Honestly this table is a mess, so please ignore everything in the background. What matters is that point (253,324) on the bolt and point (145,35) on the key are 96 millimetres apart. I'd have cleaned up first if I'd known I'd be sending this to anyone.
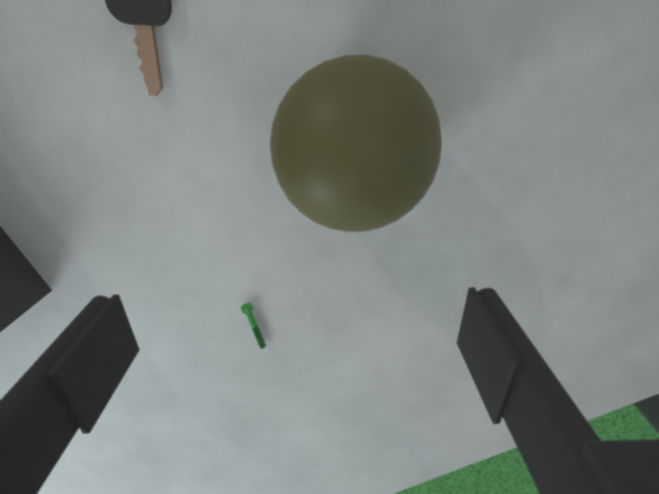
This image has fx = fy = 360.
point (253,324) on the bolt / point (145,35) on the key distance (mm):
96
